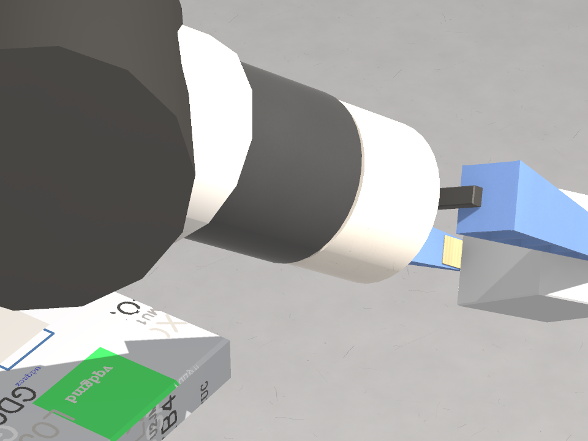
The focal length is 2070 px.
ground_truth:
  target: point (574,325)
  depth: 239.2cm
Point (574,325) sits 239.2cm from the camera.
